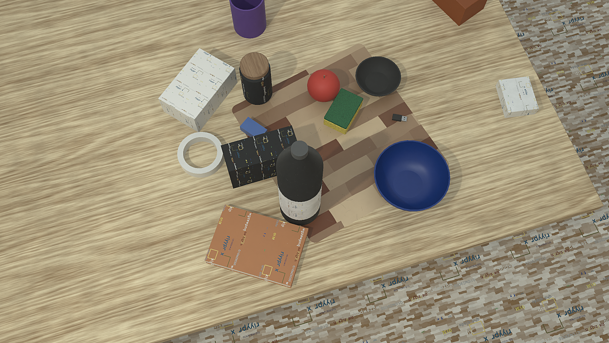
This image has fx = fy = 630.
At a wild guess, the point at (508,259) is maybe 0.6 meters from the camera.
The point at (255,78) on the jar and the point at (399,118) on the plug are 0.3 meters apart.
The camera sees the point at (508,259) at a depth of 2.2 meters.
